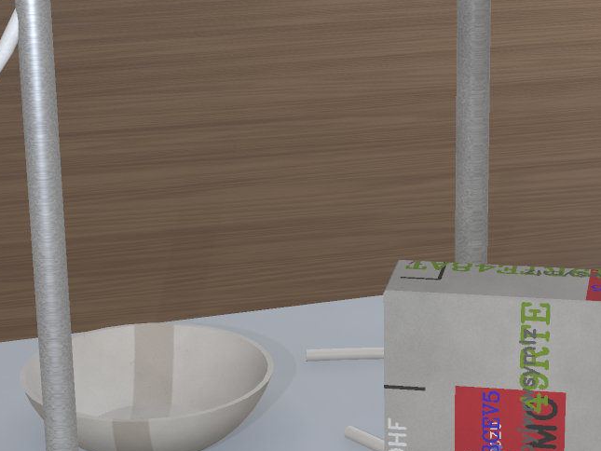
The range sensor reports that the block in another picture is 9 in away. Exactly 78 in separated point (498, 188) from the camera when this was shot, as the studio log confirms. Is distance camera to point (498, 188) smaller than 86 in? Yes
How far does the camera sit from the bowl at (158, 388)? 57 in.
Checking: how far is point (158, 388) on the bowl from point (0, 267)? I get 15 in.
